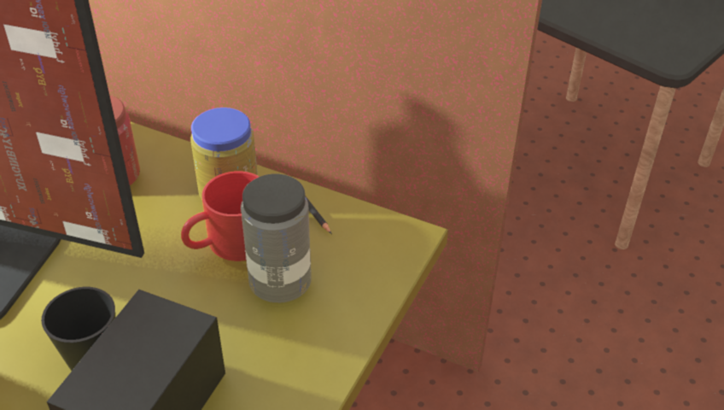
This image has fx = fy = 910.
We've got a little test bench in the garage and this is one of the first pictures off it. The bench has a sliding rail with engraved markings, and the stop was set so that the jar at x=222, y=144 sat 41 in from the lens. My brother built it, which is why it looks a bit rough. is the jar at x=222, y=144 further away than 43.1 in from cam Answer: no
